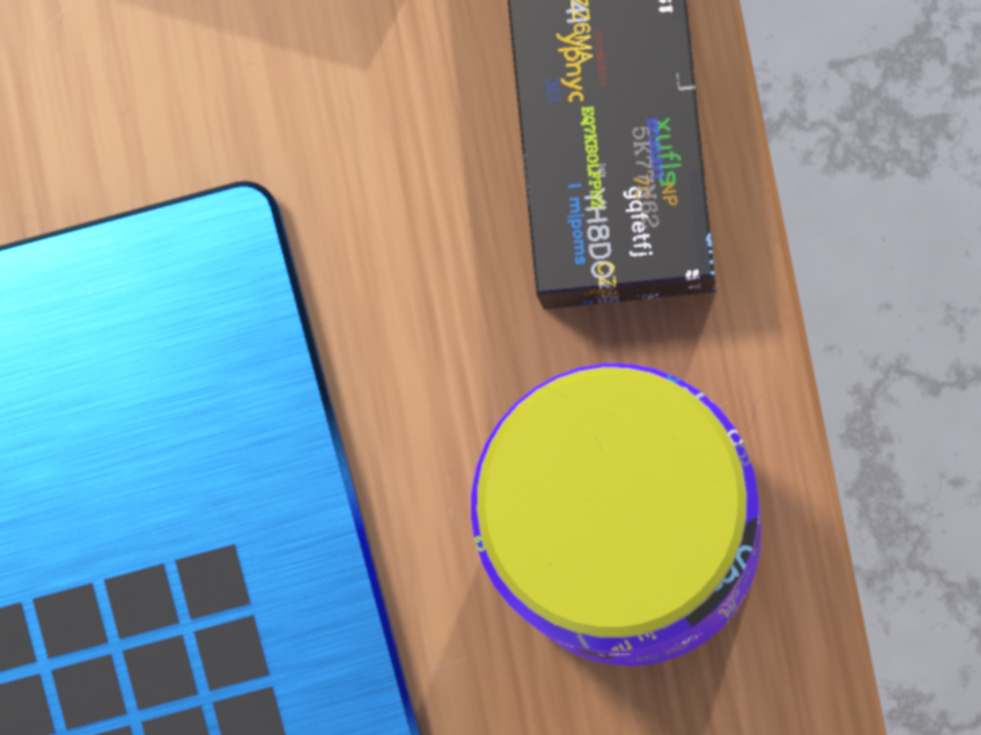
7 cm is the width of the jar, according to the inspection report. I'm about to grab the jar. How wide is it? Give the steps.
Actual span = 7.0 cm (from the question)
So the width is 7.0 cm.
